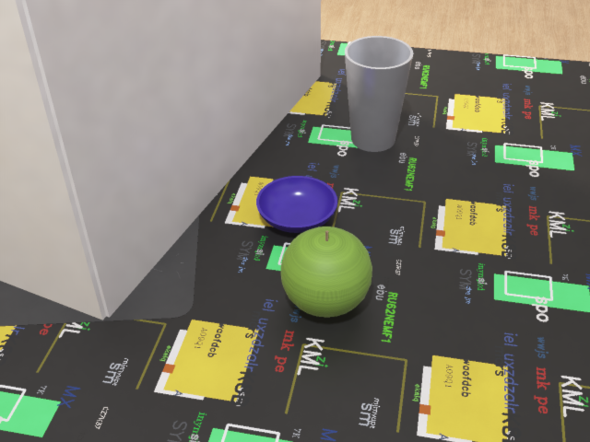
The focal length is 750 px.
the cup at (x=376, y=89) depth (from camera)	80.4 centimetres
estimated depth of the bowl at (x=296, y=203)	79.2 centimetres
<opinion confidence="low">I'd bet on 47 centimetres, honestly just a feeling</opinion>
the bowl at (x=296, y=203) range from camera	79.2 centimetres
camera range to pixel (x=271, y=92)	87 centimetres
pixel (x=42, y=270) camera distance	67.1 centimetres
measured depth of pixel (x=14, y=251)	67.3 centimetres
